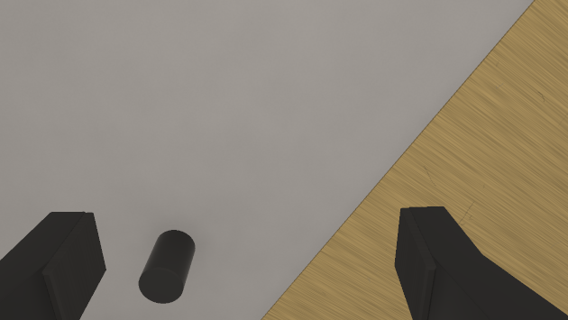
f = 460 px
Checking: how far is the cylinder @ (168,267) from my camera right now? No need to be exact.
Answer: I'd estimate 22 cm.
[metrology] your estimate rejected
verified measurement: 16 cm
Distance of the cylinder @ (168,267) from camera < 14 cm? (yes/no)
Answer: No
